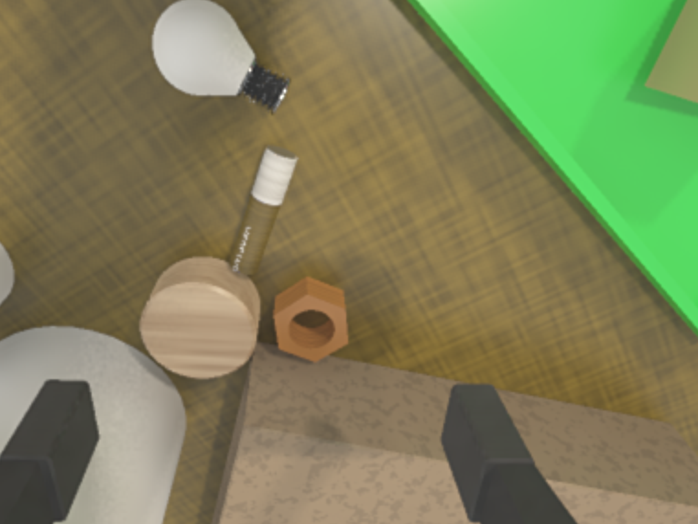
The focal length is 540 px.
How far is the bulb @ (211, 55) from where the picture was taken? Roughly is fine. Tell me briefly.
Along the camera's viewing axis, the bulb @ (211, 55) is 14 cm out.

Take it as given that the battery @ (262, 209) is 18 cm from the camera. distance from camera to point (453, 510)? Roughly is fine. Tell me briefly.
Measured from the camera, point (453, 510) is 20 cm away.

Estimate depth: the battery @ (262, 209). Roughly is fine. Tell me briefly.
Measured from the camera, the battery @ (262, 209) is 18 cm away.

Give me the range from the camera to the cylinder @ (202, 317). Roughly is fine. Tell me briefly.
Relative to the camera, the cylinder @ (202, 317) sits at a depth of 18 cm.

